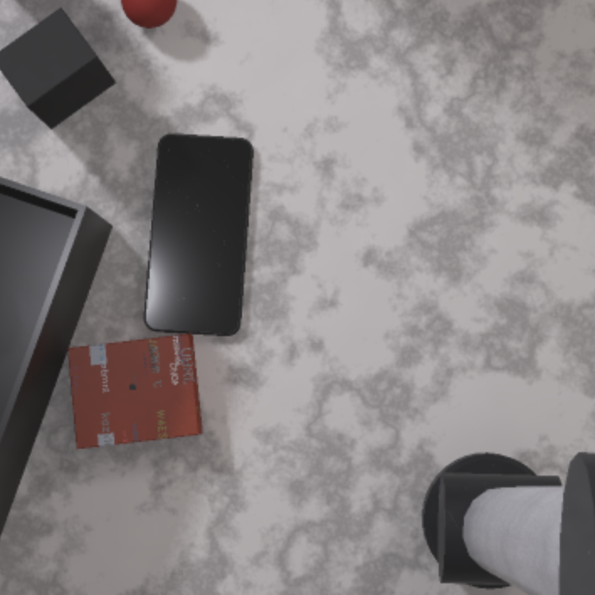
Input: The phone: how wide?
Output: 7.2 cm
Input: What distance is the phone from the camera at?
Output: 114.4 cm
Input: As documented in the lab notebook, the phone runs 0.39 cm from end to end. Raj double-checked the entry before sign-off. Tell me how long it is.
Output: I think there's been a mix-up: it looks like 15.2 cm, not 0.39 cm.
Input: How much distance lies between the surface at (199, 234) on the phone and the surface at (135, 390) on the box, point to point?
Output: 12.8 cm
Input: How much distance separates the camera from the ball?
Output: 113.4 cm
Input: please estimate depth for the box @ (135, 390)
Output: 110.6 cm
